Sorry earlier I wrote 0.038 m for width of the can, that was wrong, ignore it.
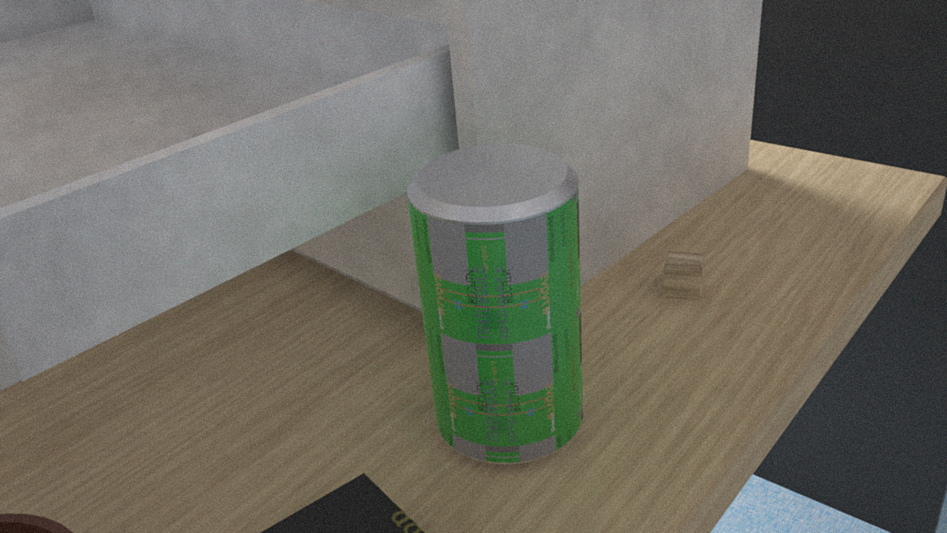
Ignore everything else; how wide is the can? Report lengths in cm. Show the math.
Depth ≈ 34.1 cm
Edges: (422, 307), (580, 301)
Apparent size = √((580 - 422)² + (307 - 301)²) = 158 px
Focal length ≈ 860 px
Actual size = depth × apparent size / focal length = 34.1 × 158 / 860 = 6.3 cm
